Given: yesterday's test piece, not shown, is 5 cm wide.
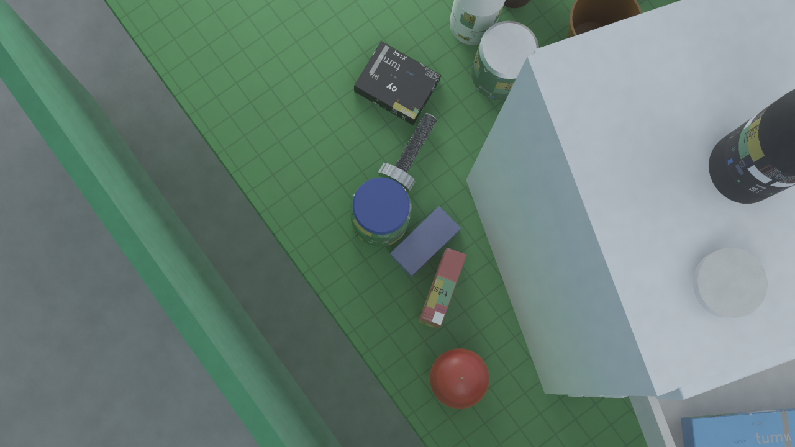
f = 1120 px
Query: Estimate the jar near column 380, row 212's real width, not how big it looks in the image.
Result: Approx. 7 cm.
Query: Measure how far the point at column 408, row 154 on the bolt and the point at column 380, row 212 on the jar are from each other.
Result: Approx. 12 cm.
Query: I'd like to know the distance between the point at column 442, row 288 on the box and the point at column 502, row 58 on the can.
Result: Approx. 29 cm.
